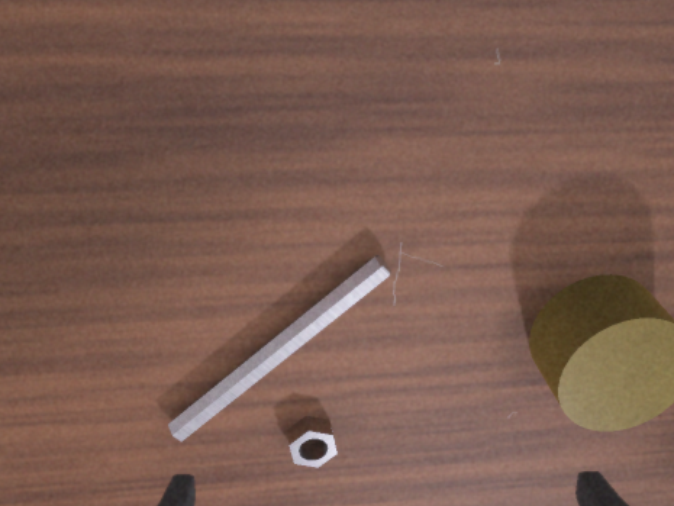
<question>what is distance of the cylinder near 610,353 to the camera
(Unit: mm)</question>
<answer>The depth of the cylinder near 610,353 is 204mm.</answer>
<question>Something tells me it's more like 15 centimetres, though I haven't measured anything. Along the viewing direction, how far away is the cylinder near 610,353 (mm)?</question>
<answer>Measured from the camera, the cylinder near 610,353 is 204mm away.</answer>
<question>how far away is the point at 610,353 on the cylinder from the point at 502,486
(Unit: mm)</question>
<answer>Straight-line distance, the point at 610,353 on the cylinder to the point at 502,486: 73mm.</answer>
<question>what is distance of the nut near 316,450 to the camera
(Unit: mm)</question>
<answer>In camera coordinates, the nut near 316,450 has a depth of 231mm.</answer>
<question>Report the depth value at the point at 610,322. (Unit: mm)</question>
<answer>The point at 610,322 is at a depth of 200mm.</answer>
